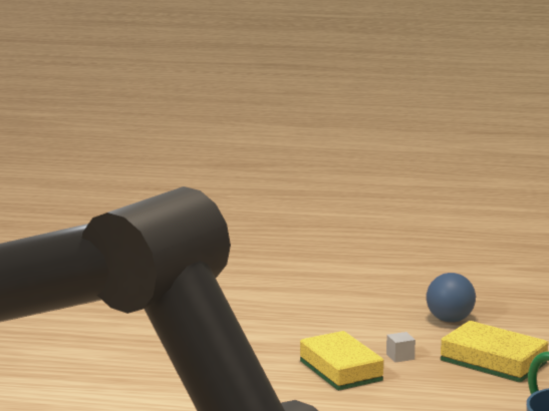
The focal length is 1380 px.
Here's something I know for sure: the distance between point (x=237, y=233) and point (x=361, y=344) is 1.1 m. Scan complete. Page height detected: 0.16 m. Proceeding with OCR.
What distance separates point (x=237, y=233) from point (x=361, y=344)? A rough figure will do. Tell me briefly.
1.1 m
